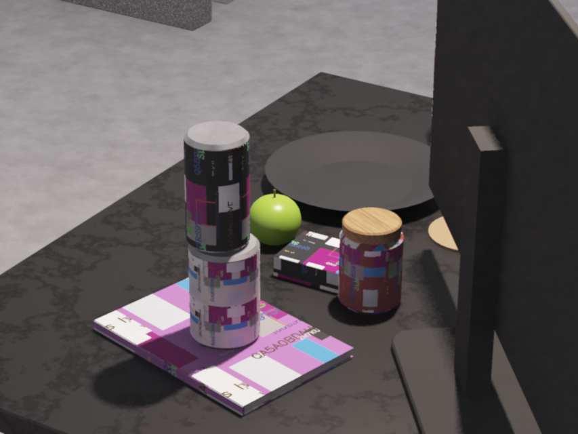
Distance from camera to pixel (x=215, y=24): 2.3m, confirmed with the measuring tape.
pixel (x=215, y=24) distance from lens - 2.3m
